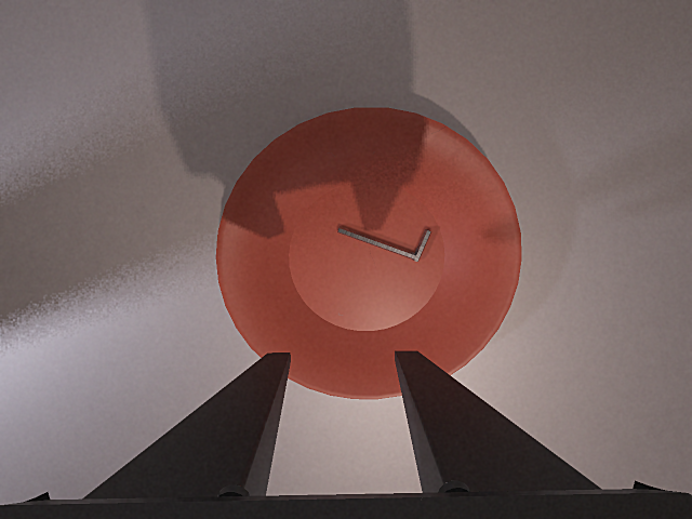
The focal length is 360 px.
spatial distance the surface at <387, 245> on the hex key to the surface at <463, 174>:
4.7cm.
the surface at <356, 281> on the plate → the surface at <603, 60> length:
15cm.
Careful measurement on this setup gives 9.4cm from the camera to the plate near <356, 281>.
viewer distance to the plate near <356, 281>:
9.4cm.
